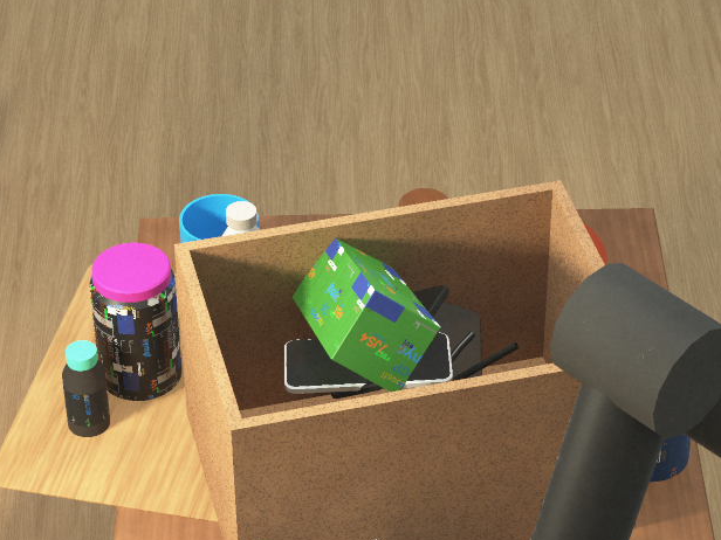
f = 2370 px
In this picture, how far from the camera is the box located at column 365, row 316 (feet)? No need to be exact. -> 7 ft or so.
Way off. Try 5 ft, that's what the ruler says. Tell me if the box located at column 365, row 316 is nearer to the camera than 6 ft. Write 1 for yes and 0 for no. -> 1
